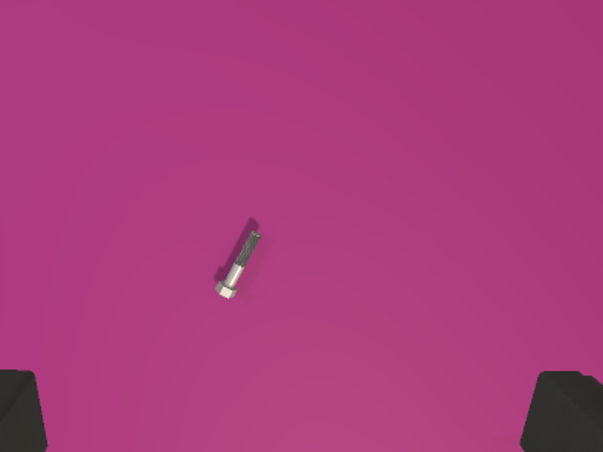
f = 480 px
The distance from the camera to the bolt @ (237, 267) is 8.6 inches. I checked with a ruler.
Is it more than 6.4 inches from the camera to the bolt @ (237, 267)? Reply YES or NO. YES
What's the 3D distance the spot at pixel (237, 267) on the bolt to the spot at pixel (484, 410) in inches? About 6.3 inches
